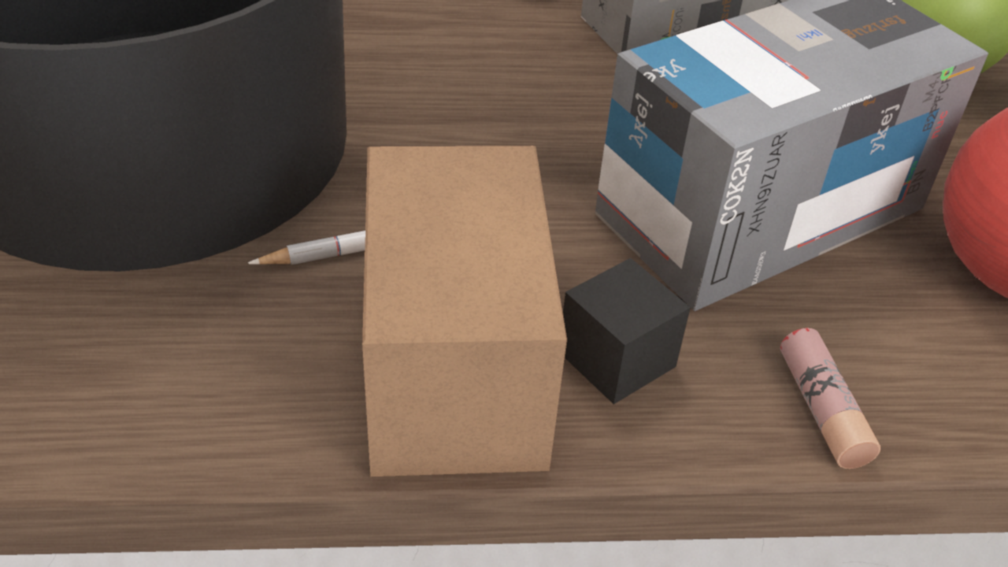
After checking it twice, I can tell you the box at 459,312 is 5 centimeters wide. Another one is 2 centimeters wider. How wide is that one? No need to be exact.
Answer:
7 centimeters
